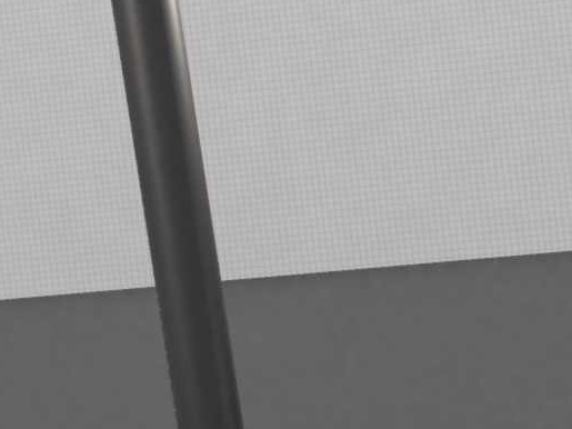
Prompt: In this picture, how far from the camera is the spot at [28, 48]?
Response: That's 22.9 feet.

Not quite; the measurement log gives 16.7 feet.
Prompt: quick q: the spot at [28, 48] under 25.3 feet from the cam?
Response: Yes

